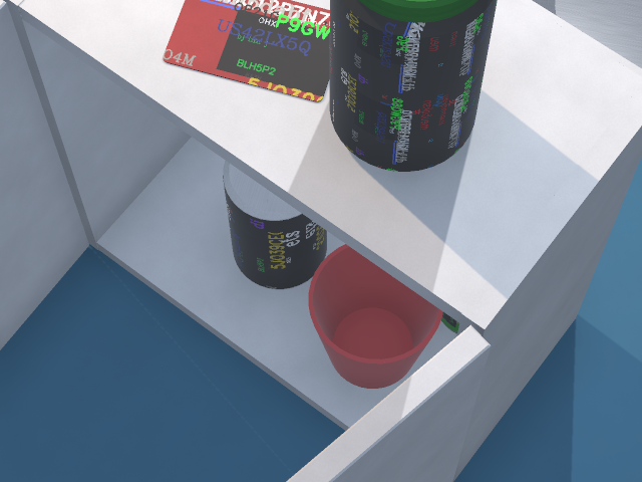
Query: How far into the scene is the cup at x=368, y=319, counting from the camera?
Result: about 106.3 centimeters
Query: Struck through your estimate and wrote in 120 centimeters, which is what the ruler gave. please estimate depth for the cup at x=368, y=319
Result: 120 centimeters
